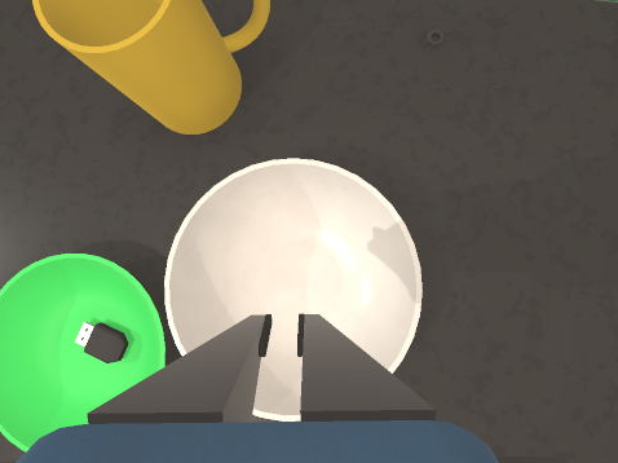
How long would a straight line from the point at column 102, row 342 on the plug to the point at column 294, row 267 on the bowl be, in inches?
5.2
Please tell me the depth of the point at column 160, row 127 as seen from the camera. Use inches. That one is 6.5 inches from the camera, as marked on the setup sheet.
6.5
